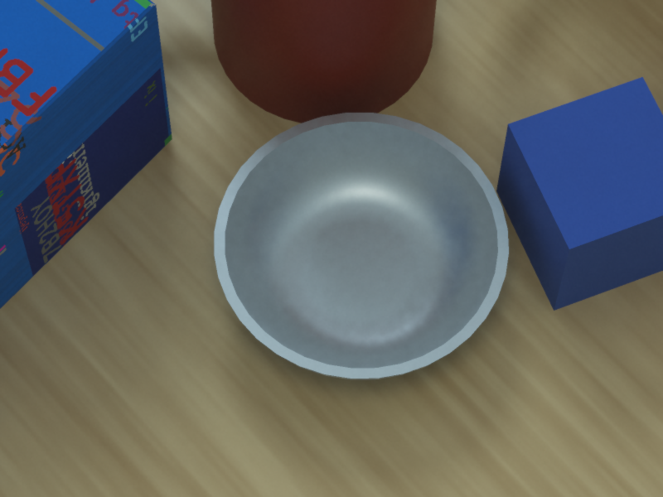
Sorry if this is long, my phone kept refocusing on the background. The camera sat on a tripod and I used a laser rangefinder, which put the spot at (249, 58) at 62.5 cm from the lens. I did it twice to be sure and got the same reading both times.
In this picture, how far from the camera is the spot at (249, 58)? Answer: 62.5 cm
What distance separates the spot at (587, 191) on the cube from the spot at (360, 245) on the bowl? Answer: 7.1 cm
